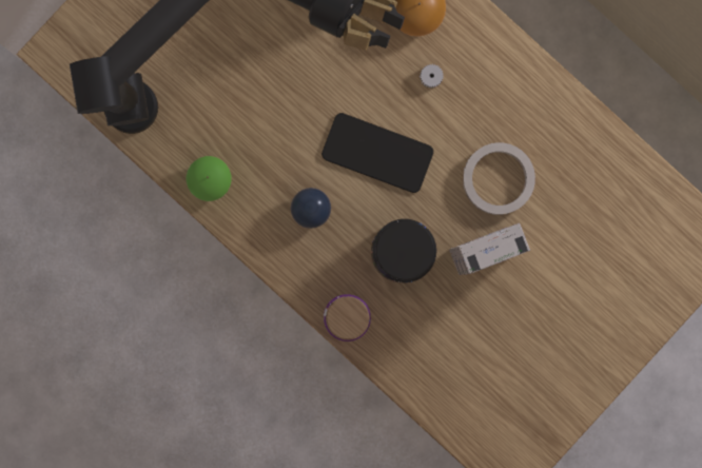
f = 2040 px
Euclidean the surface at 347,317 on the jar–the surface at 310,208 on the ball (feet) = 0.6
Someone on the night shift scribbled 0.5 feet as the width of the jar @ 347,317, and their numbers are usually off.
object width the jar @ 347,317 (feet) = 0.2
